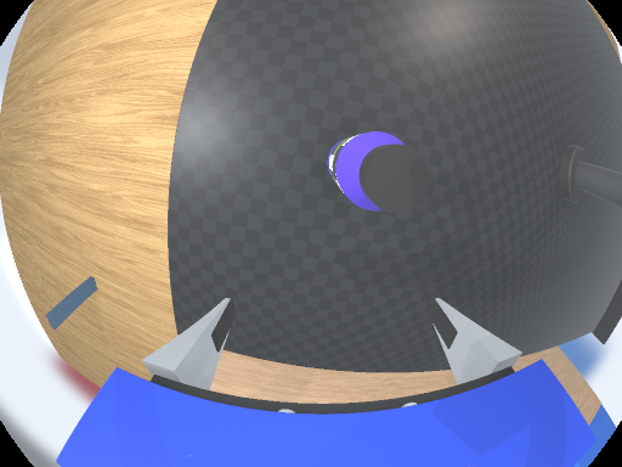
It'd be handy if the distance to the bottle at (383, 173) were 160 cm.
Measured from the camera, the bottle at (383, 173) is 8.7 cm away.
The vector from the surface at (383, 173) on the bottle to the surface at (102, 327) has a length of 275.3 cm.
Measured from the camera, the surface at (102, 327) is 146.2 cm away.
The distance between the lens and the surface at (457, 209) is 19.8 cm.
